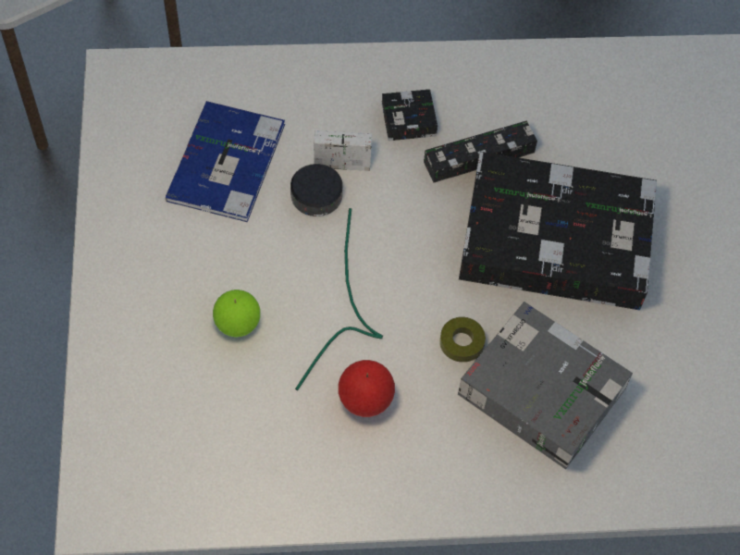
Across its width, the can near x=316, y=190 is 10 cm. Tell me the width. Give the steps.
Physical size = 10.0 cm (as stated)
There's nothing to calculate: the width is 10.0 cm.
